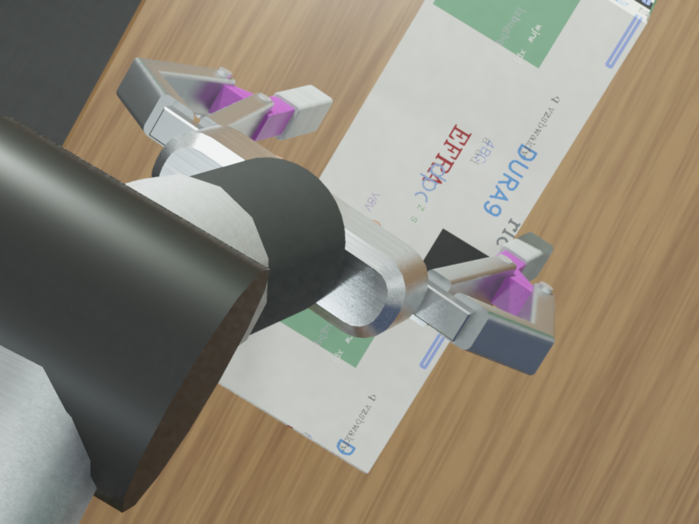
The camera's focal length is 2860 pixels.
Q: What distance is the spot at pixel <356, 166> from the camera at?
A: 906 mm.
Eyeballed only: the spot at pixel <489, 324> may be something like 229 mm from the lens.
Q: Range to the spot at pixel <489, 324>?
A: 815 mm.
